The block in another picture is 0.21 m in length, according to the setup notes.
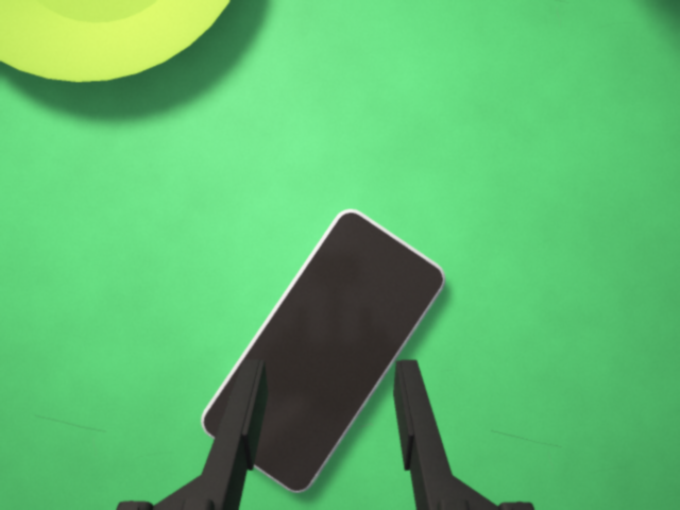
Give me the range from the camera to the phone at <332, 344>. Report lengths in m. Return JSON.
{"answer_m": 0.229}

